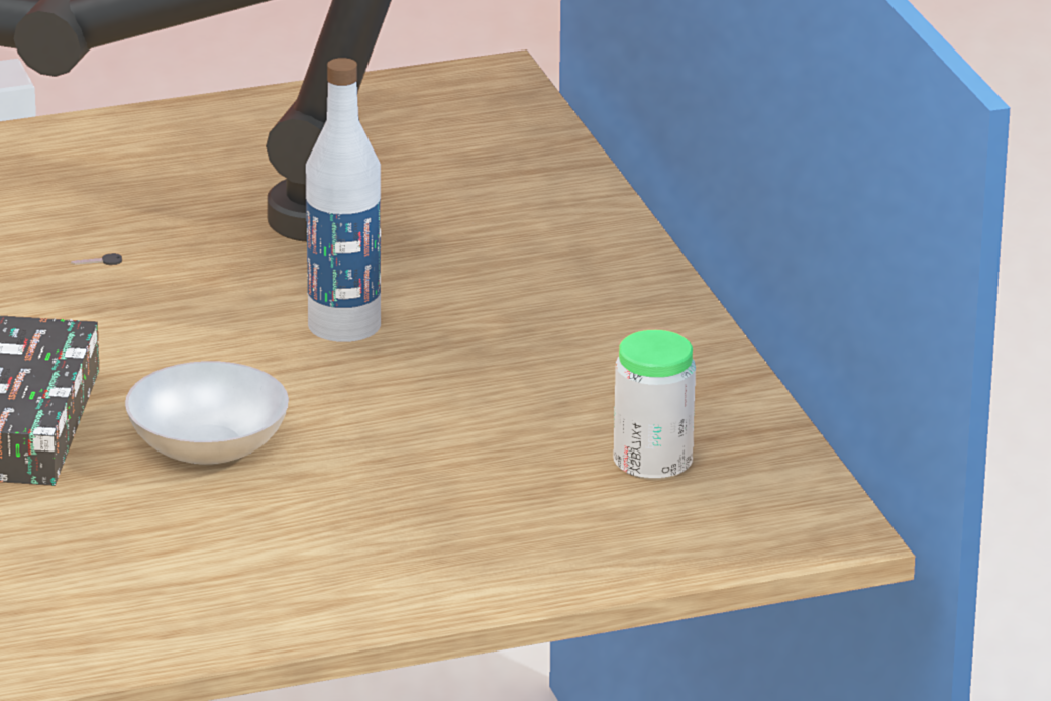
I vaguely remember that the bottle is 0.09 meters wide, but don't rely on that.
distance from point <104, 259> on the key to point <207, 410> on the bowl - 0.36 meters
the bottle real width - 0.08 meters
